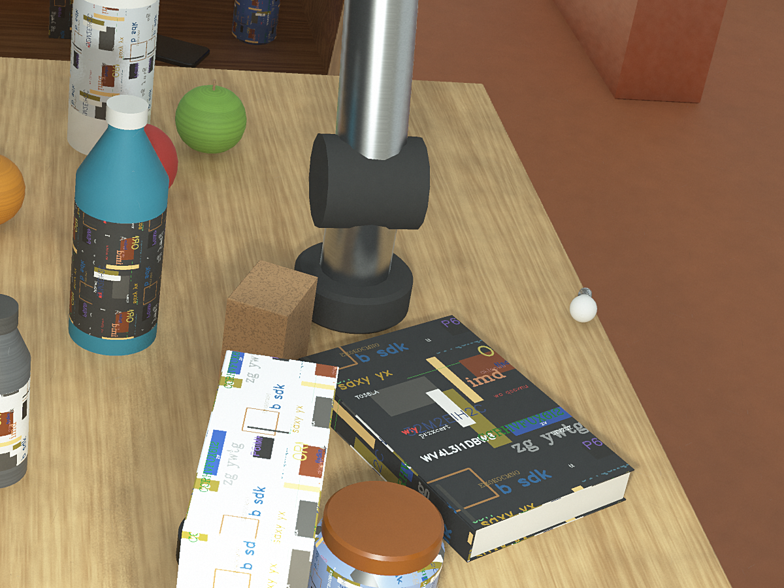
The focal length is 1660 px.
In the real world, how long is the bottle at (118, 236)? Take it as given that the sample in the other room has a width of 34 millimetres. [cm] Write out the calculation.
Distance from the camera ~ 123.9 cm
Edges: (109, 354), (128, 94)
Size in pixels = sqrt((128 - 109)**2 + (354 - 94)**2) = 261 px
Actual size = distance from the camera * size in pixels / focal length = 123.9 * 261 / 1660 = 19.5 cm
